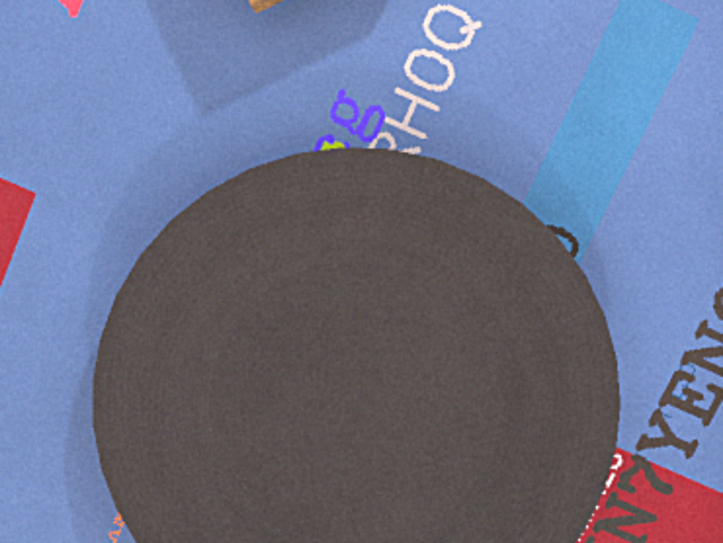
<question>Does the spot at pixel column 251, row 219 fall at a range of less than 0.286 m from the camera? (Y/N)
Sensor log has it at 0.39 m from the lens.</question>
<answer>N</answer>
